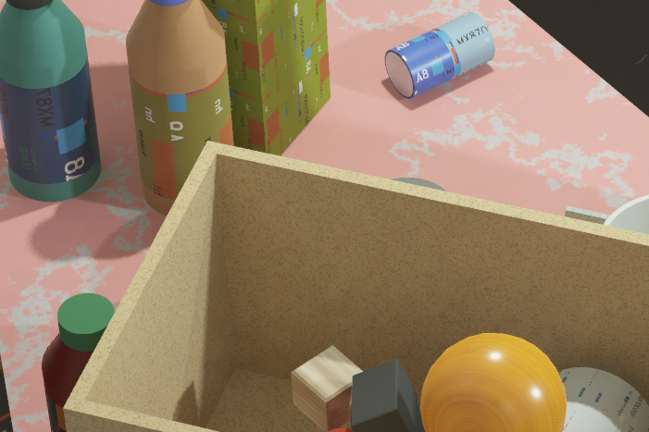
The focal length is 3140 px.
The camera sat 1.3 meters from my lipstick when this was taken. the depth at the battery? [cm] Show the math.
True size: about 3.2 cm
Edge pixels: (428, 31), (451, 79)
Size in pixels = sqrt((451 - 428)^2 + (79 - 31)^2) = 53 px
Depth = focal length * true size / size in pixels = 3140 * 3.2 / 53 = 189.6 cm
